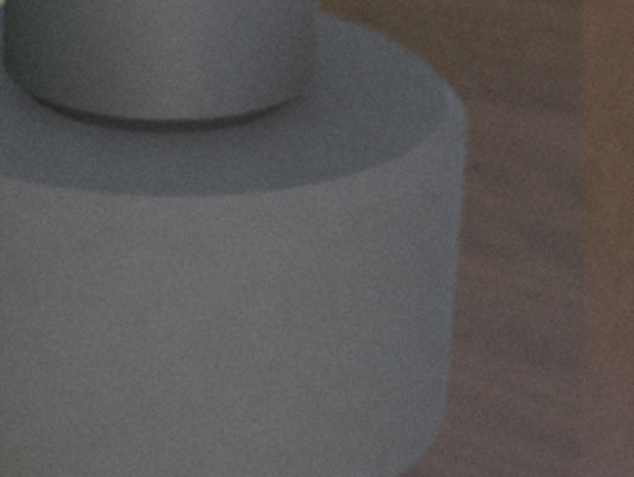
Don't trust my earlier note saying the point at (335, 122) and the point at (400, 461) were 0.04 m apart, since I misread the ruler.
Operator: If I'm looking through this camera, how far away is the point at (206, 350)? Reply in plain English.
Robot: 0.33 m from the camera.
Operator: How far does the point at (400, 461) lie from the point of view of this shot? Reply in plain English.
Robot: It's about 0.35 m away.
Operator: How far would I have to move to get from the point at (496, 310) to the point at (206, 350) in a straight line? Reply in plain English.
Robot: It's about 2.15 m.
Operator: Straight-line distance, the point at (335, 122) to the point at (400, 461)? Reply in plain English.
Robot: Roughly 0.05 m in a straight line.
